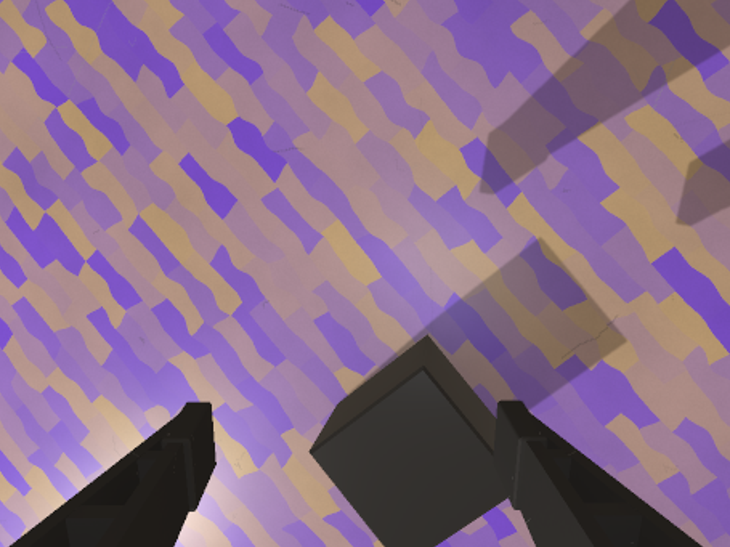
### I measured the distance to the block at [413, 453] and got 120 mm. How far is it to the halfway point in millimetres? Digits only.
60

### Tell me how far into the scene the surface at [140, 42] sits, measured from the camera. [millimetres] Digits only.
161

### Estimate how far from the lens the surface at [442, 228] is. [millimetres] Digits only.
151

